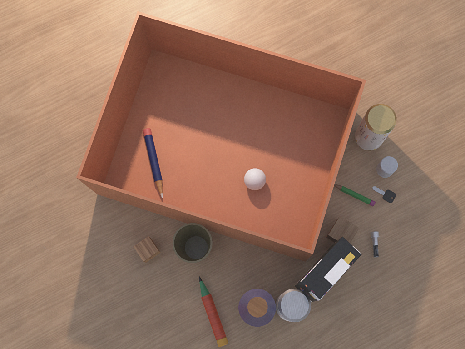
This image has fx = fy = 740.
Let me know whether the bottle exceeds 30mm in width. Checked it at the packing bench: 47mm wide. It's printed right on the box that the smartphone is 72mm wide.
yes

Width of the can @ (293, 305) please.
about 45mm

